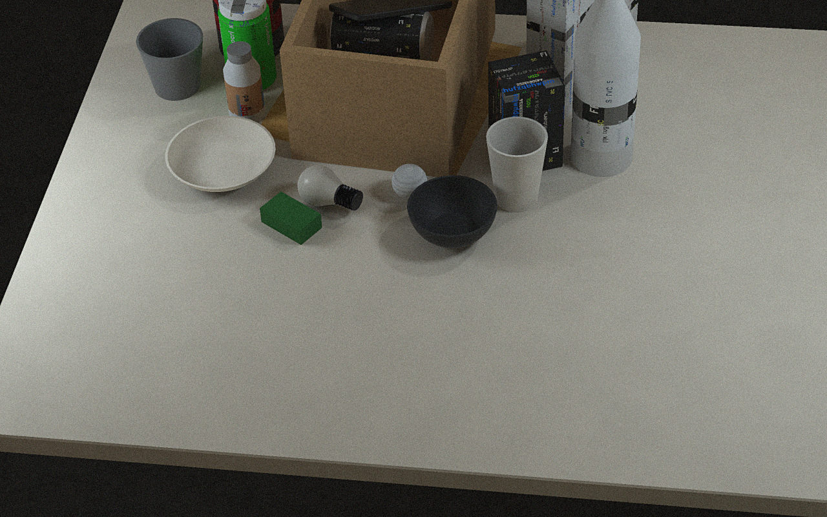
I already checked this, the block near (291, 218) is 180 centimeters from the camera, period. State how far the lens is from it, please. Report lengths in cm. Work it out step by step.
Distance from the camera ≈ 180.0 cm (your figure)
Answer: 180.0 cm
